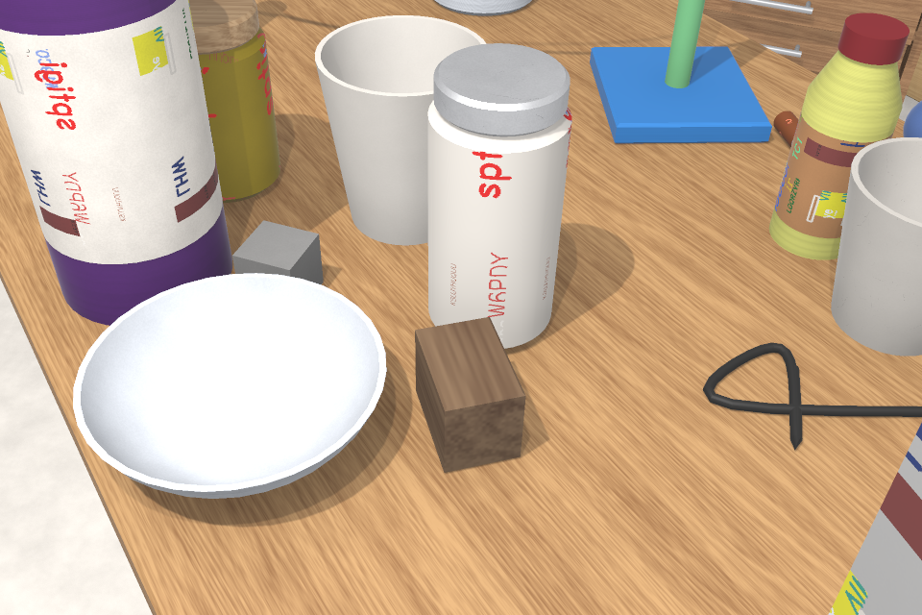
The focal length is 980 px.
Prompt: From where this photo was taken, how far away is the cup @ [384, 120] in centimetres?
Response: 47.9

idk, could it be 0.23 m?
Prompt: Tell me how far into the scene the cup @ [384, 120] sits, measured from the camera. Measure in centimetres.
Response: 47.9

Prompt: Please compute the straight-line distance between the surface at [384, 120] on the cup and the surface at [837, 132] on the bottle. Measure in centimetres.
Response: 22.7

